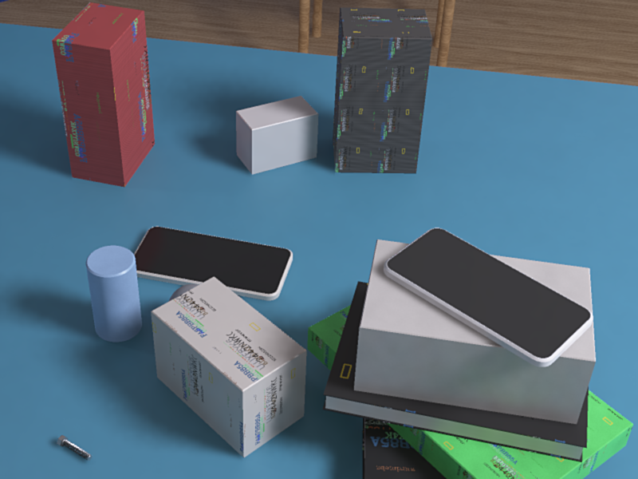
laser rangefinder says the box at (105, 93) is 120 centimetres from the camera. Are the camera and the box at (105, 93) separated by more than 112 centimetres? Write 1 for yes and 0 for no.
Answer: 1
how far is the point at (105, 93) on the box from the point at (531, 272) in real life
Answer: 57.5 centimetres.
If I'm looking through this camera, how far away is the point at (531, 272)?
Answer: 92.2 centimetres.
